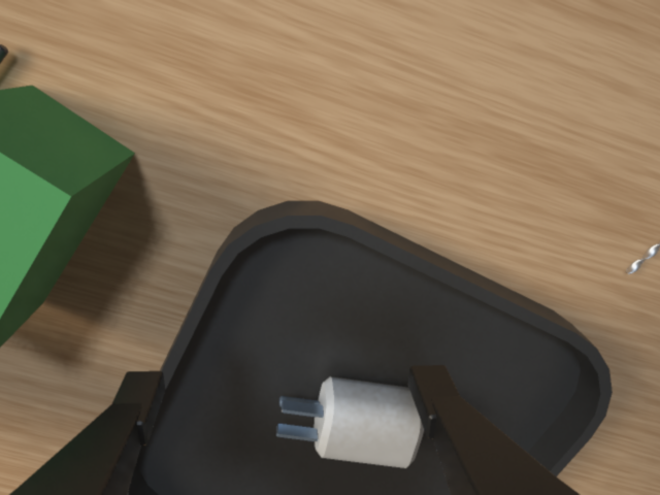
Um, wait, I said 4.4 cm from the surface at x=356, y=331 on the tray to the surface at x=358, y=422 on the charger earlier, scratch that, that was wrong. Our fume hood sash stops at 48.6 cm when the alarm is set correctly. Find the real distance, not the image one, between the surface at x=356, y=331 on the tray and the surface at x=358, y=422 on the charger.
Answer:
3.8 cm
